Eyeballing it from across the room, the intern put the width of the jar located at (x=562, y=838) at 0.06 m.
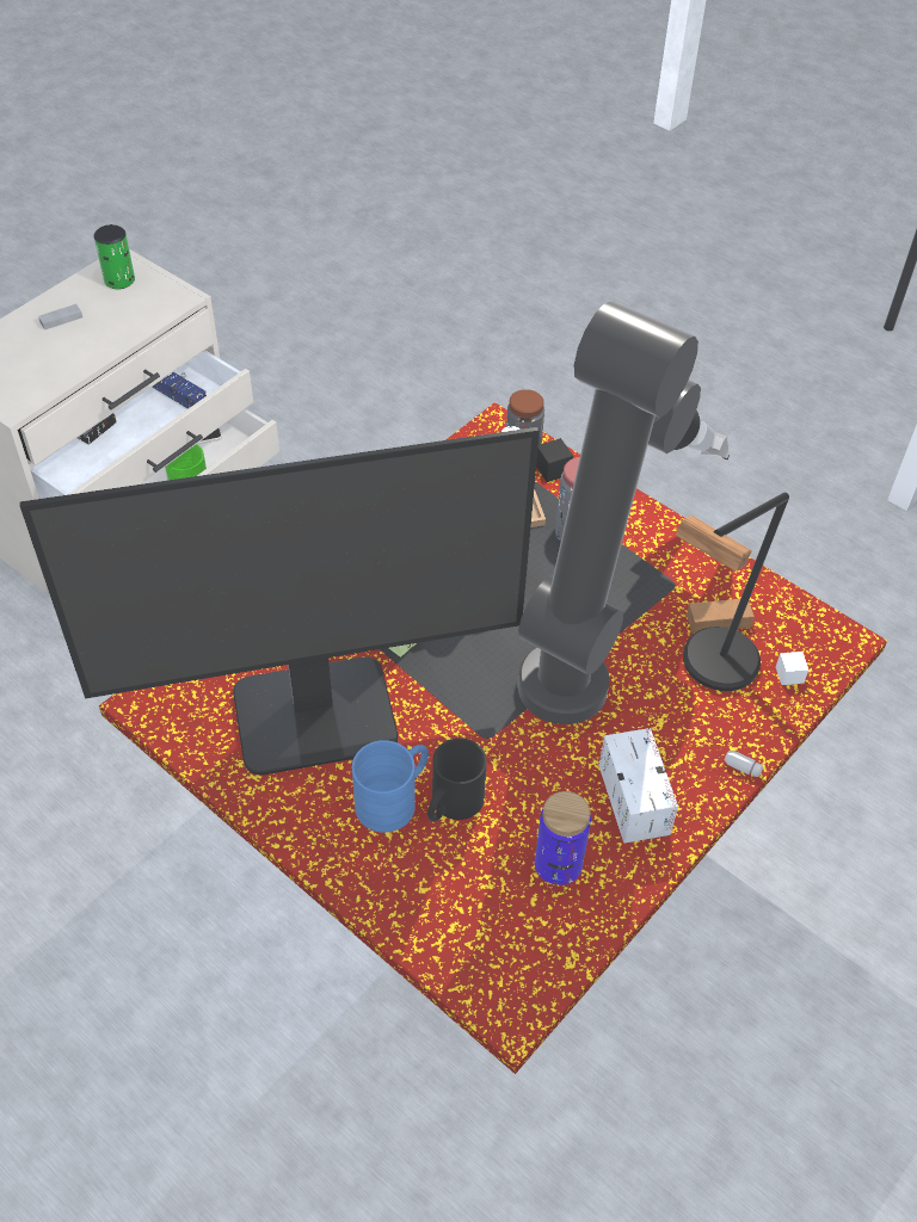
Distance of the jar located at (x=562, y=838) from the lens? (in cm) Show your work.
True size ≈ 6.0 cm
Edge pixels: (539, 833), (586, 842)
Size in the image = √((586 − 539)² + (842 − 833)²) = 48 px
Focal length ≈ 1340 px
Depth = focal length × true size / size in the image = 1340 × 6.0 / 48 = 167.5 cm
